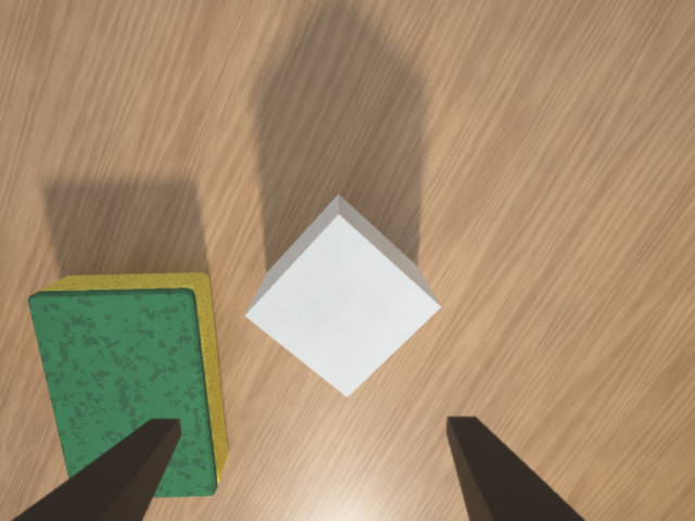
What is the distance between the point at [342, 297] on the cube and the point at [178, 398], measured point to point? 10 cm
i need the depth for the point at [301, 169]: 21.3 cm
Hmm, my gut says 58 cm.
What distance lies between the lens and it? 21.3 cm
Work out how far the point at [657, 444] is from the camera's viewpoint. 26 cm
